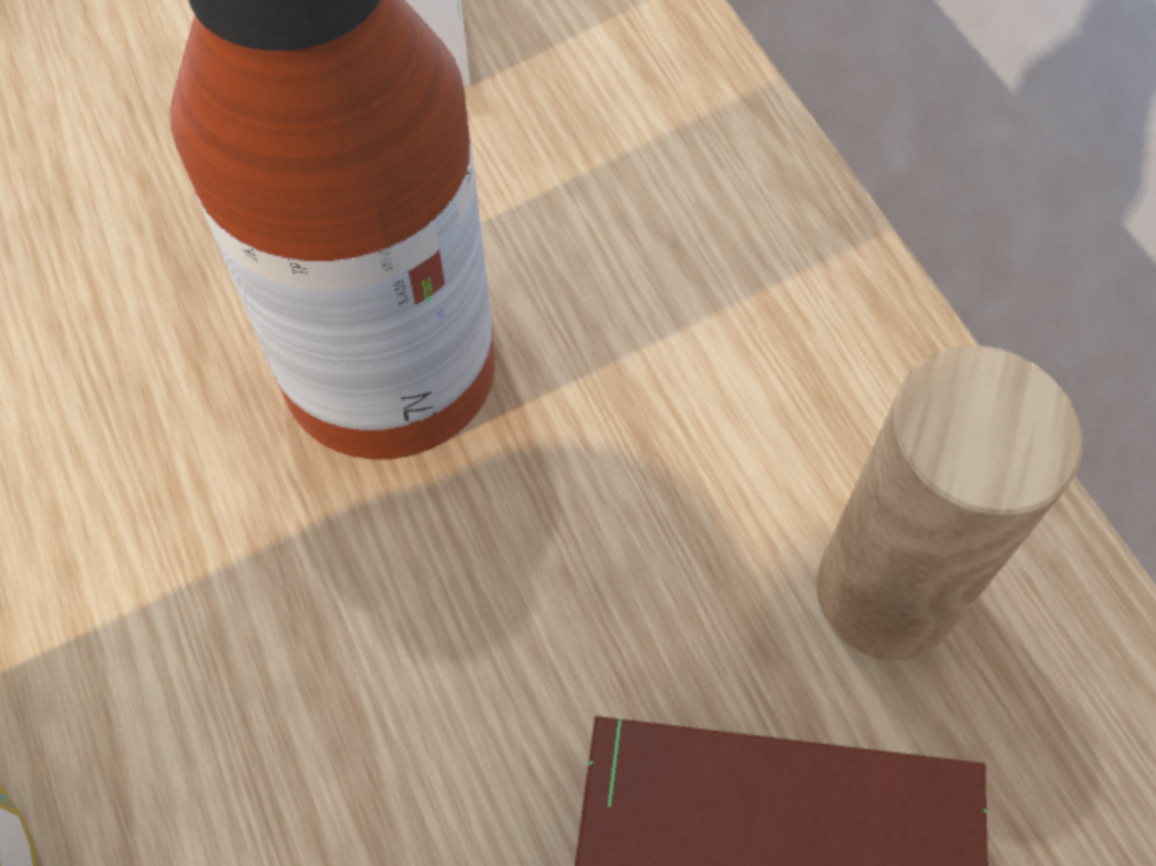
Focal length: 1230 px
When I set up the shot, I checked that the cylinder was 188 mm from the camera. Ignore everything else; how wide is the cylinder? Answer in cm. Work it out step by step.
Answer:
Depth = 18.8 cm (from the question)
Opposite edges: (873, 449), (1009, 558)
Size in pixels = sqrt((1009 - 873)**2 + (558 - 449)**2) = 174 px
Physical size = depth * size in pixels / focal length = 18.8 * 174 / 1230 = 2.7 cm
